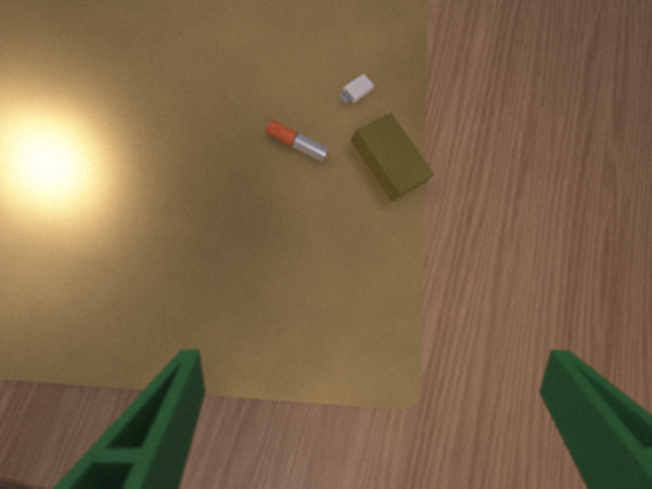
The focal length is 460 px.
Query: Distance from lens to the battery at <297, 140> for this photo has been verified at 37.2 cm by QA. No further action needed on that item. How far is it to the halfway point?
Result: 18.6 cm
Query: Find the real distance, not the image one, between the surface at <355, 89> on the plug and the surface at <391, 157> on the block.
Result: 7.4 cm
